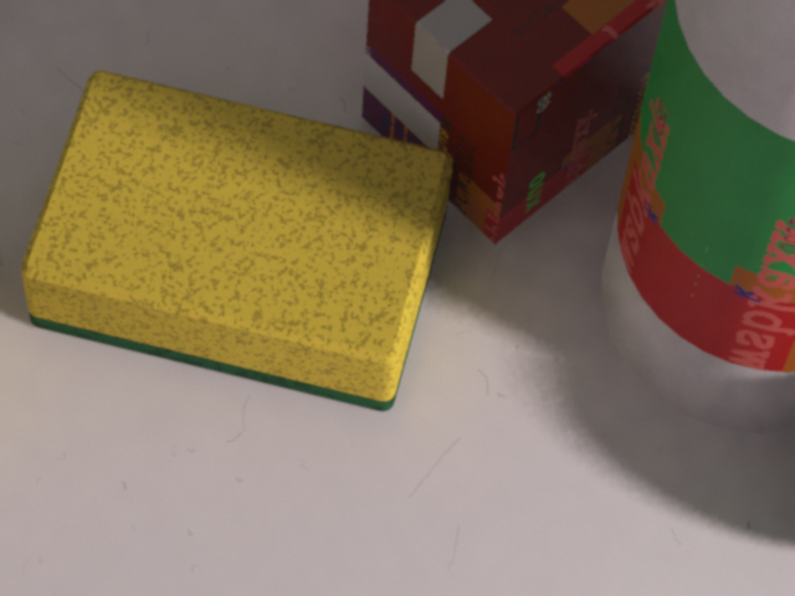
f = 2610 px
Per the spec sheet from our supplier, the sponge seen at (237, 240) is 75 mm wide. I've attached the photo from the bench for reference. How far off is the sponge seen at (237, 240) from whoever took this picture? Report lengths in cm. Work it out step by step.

Actual size: about 7.5 cm (as stated)
Edges: (202, 366), (265, 109)
Size in pixels = sqrt((265 - 202)^2 + (366 - 109)^2) = 265 px
Depth = focal length * actual size / size in pixels = 2610 * 7.5 / 265 = 73.9 cm
